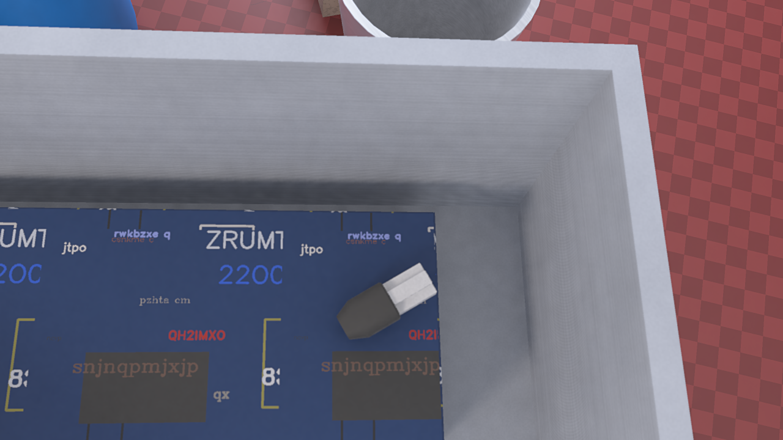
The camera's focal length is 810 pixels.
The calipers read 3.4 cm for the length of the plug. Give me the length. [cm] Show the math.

Actual span ≈ 3.4 cm (from the question)
So the length is 3.4 cm.
